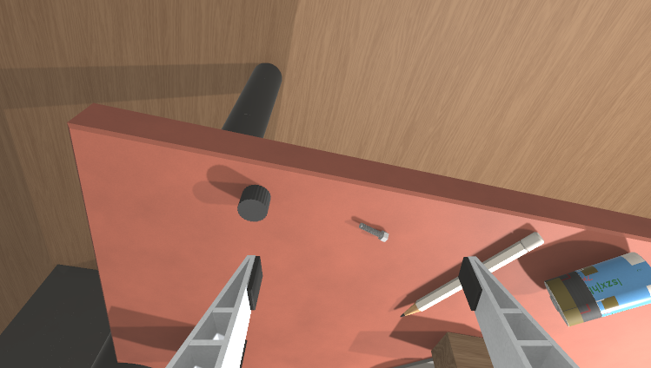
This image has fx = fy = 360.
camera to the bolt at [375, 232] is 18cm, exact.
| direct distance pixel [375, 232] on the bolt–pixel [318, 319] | 9cm. |
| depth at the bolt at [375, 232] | 18cm. |
